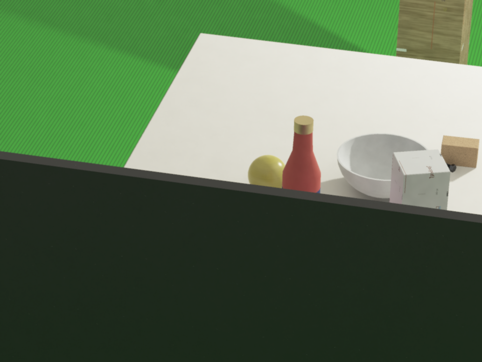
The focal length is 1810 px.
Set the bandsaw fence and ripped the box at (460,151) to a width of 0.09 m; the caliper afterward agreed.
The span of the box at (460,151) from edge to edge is 0.09 m.
